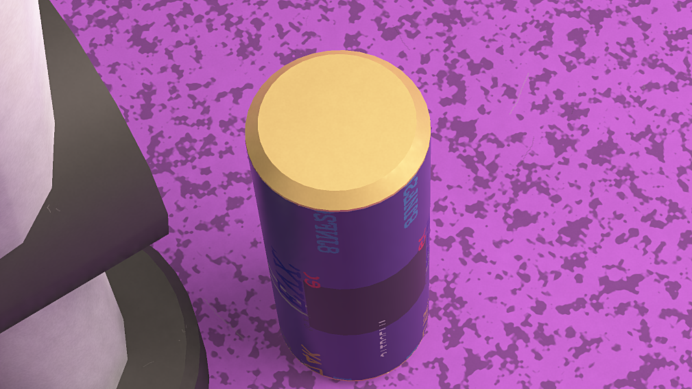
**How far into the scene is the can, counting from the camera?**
46 cm

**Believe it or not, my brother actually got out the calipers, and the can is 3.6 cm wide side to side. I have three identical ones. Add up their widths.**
10.8 cm

